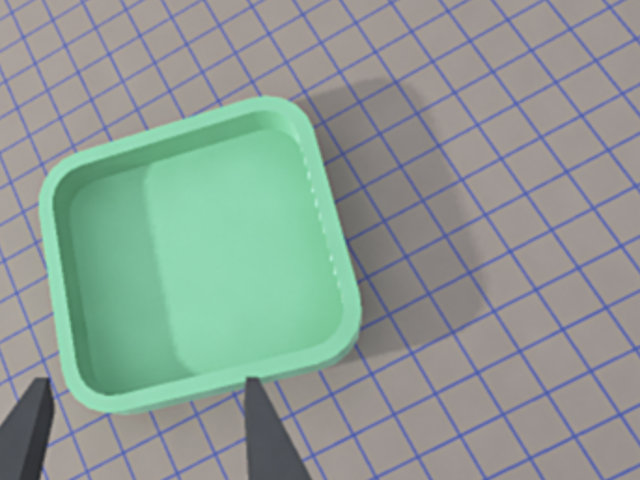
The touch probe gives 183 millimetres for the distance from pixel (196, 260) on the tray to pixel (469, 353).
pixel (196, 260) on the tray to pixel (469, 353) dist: 183 millimetres
